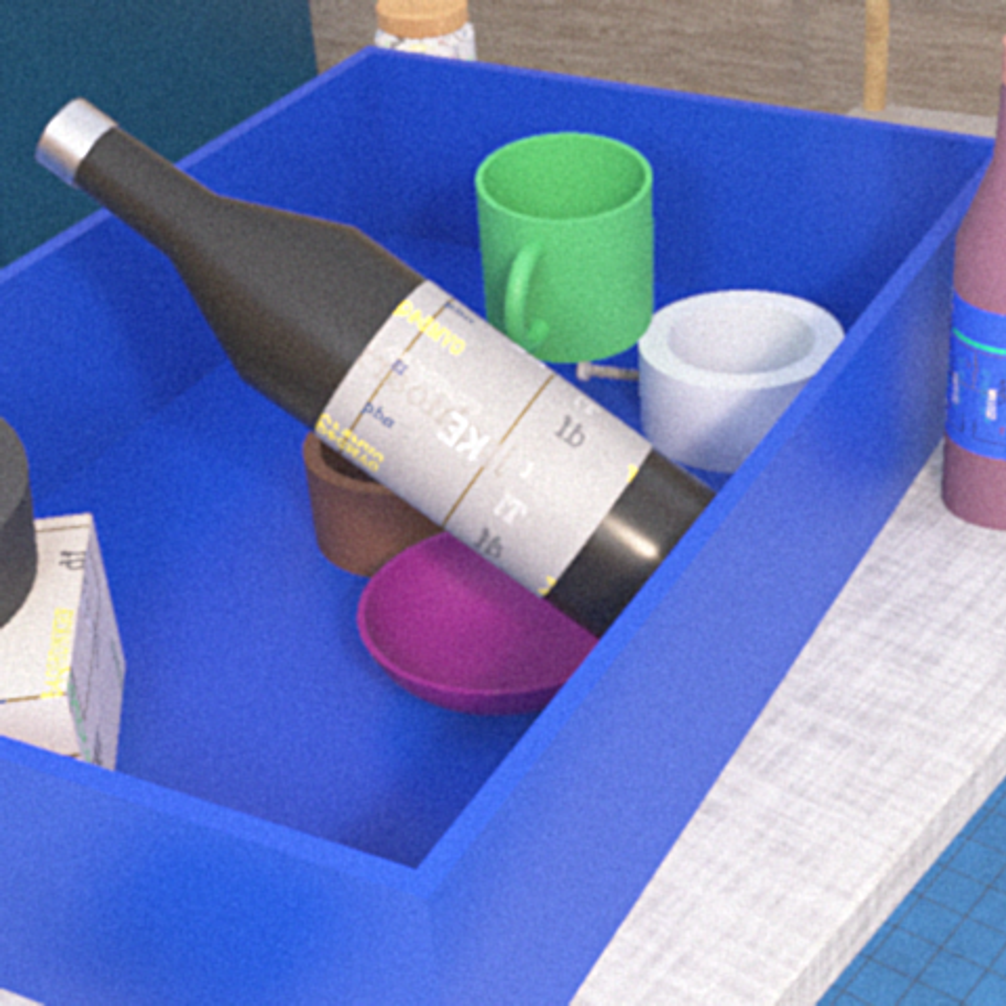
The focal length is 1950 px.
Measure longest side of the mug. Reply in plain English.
The span of the mug along its longest direction is 0.118 m.
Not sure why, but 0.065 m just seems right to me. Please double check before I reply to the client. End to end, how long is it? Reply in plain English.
Along its longest axis, the mug measures 0.118 m.
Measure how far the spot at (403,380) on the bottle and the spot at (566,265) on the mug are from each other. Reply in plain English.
Taking depth into account, the spot at (403,380) on the bottle and the spot at (566,265) on the mug are 0.218 m apart.
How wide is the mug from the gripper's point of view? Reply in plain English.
The mug measures 0.082 m across.
